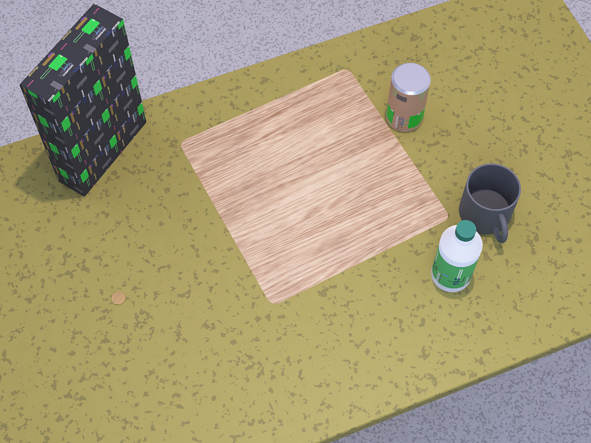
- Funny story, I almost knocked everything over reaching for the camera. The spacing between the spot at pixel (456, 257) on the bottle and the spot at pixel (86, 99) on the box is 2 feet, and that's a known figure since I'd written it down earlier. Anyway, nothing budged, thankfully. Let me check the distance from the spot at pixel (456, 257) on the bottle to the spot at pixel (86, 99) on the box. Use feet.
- 2 feet
